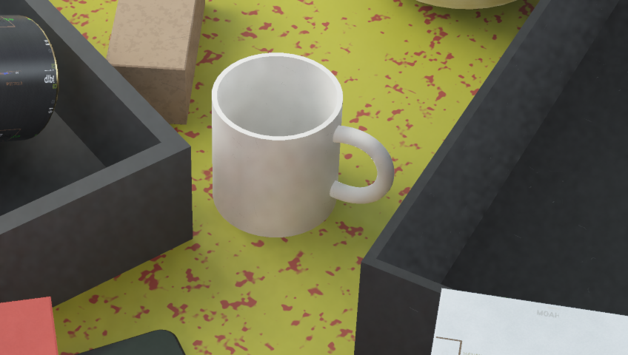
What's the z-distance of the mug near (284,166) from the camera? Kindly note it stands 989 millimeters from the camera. It's 989 millimeters away.
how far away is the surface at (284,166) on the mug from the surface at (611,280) Straight line: 201 millimeters.
